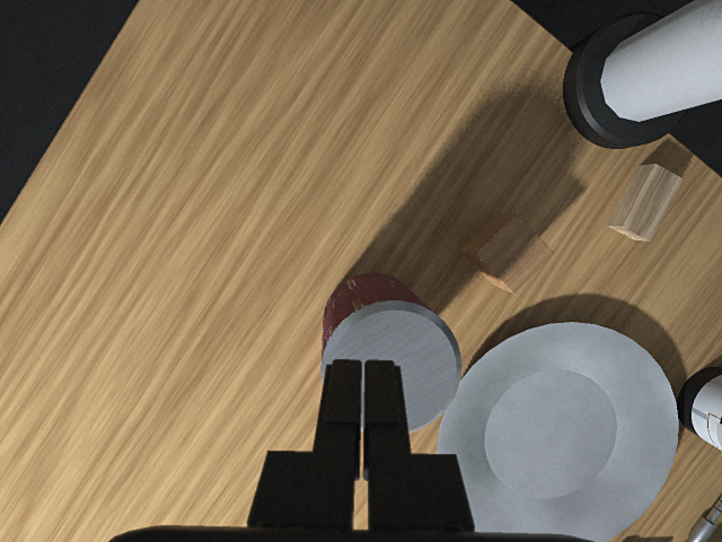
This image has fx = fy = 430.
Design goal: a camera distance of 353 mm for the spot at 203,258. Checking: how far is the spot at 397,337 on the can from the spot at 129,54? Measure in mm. About 261 mm
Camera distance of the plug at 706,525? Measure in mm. About 366 mm
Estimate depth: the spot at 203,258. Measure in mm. About 312 mm
